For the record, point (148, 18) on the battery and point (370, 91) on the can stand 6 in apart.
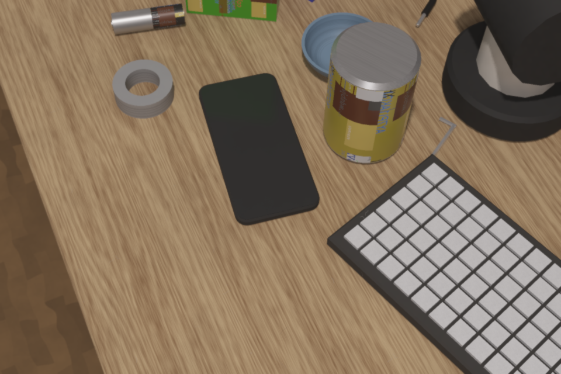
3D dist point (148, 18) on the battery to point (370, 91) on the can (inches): 6
